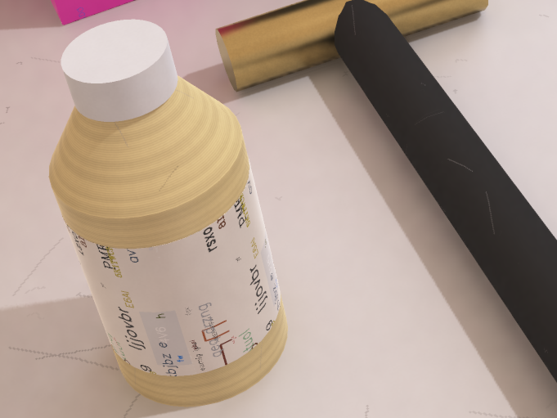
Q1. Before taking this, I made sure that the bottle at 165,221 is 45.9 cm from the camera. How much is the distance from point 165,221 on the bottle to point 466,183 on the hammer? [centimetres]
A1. 15.2 centimetres

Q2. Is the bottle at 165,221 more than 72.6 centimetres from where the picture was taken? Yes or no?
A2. no

